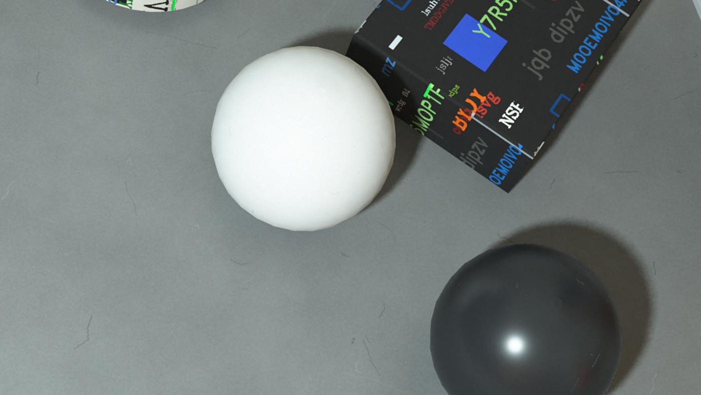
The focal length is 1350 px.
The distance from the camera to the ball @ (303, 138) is 389 millimetres.
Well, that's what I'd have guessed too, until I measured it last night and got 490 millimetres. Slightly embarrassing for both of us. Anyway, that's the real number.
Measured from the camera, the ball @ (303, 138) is 490 millimetres away.
